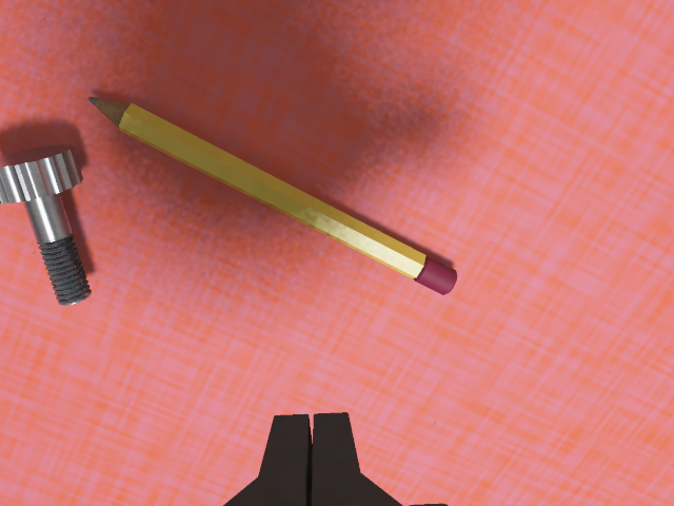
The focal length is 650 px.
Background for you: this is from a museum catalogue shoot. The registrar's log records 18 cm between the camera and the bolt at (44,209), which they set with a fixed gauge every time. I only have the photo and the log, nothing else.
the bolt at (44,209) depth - 18 cm
